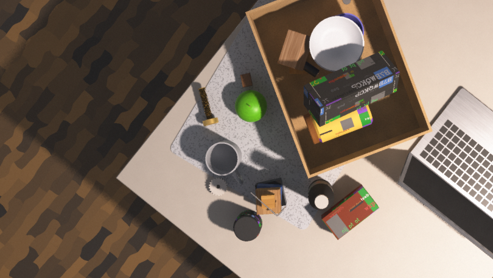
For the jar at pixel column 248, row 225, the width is 0.06 m.
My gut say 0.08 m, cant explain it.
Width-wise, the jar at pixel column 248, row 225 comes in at 0.06 m.
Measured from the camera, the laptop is 2.13 m away.
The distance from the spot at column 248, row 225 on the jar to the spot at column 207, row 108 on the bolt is 0.3 m.
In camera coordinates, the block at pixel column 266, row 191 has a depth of 1.97 m.
